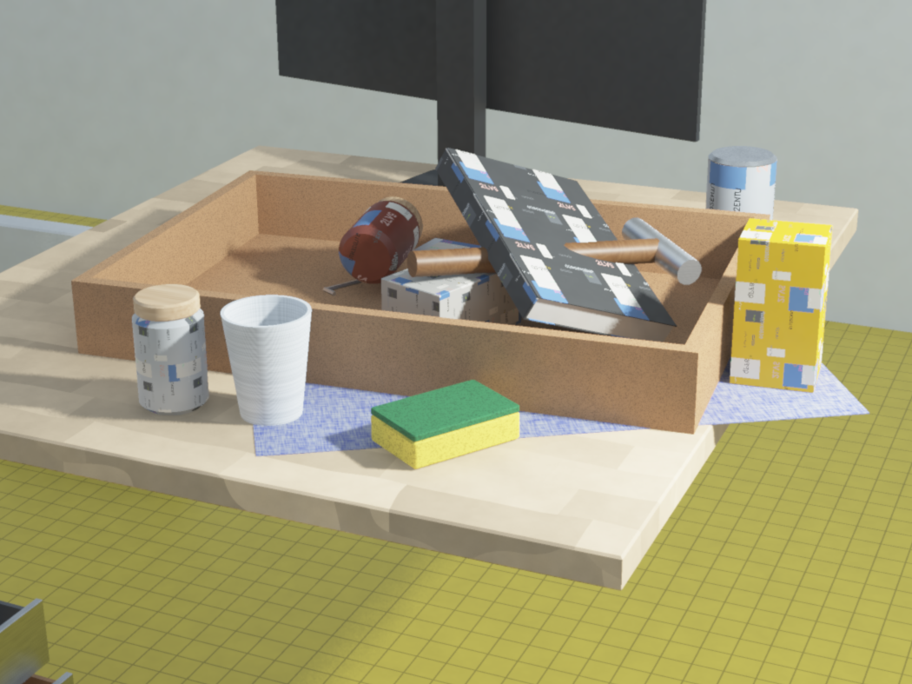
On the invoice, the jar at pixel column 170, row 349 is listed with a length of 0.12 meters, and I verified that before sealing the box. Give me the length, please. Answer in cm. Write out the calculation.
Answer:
True size = 12.0 cm (your figure)
Answer: 12.0 cm
